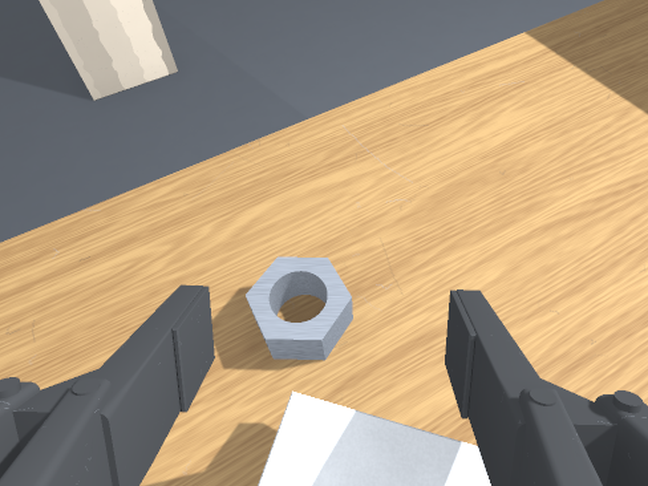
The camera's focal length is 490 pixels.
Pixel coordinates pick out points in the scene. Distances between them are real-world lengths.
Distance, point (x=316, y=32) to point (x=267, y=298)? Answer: Approximately 161.4 centimeters.
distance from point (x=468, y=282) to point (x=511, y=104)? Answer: Approximately 13.4 centimeters.
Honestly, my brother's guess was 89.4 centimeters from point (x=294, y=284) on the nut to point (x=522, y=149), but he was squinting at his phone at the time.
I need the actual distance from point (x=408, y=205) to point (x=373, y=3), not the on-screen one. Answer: Approximately 170.4 centimeters.
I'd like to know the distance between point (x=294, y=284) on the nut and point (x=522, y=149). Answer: Approximately 15.4 centimeters.
